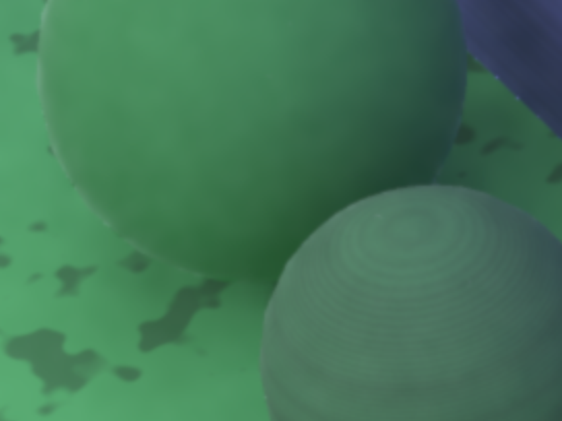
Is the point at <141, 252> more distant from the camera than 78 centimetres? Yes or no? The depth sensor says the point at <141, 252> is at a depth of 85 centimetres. Yes
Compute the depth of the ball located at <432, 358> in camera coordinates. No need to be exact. 75 centimetres
